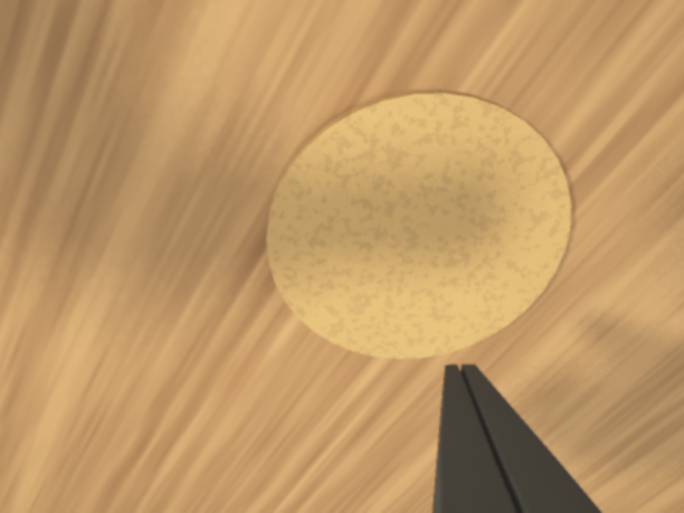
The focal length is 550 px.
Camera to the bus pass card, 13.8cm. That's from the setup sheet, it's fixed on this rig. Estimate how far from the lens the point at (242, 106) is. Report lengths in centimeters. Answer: Approximately 14.8 cm
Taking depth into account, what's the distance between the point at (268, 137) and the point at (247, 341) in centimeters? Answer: Approximately 7.5 cm
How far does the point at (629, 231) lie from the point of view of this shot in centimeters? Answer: Approximately 17.7 cm
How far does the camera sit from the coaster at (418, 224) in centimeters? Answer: Approximately 16.6 cm
